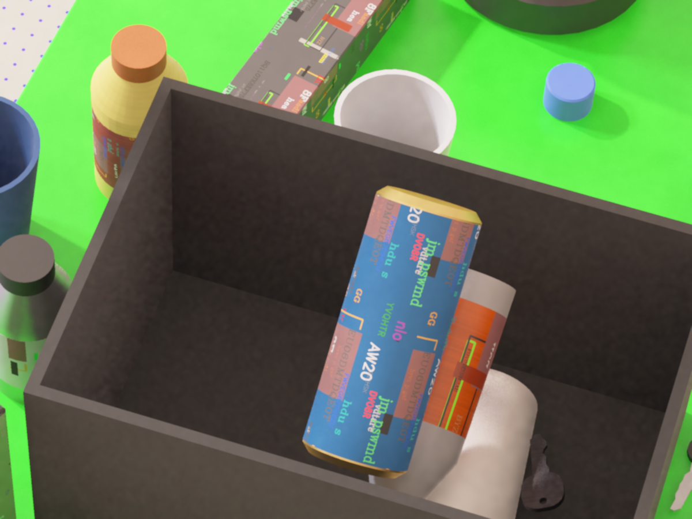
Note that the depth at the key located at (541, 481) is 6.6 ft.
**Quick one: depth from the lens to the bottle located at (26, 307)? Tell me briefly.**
It's 6.6 ft away.

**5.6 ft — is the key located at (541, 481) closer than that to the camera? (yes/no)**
no

